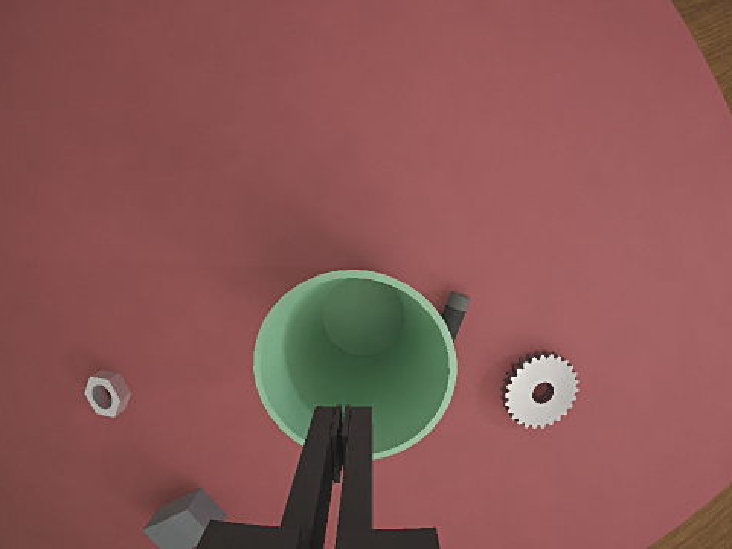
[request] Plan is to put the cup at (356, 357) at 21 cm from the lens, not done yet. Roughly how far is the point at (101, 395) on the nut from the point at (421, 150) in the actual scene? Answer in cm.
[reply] 30.9
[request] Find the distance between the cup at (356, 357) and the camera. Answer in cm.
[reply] 27.5
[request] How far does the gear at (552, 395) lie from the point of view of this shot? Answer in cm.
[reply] 27
